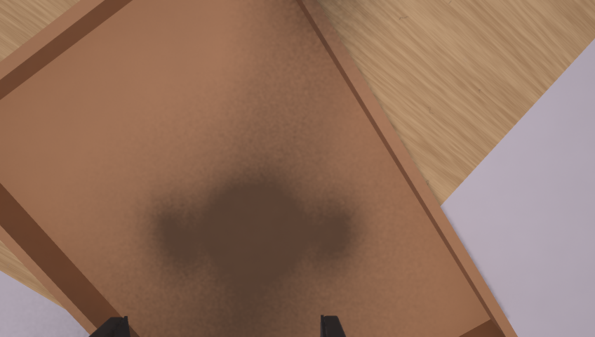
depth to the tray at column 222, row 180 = 8 inches
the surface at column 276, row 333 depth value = 9 inches
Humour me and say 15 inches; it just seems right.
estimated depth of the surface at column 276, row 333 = 9 inches
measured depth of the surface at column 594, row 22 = 8 inches
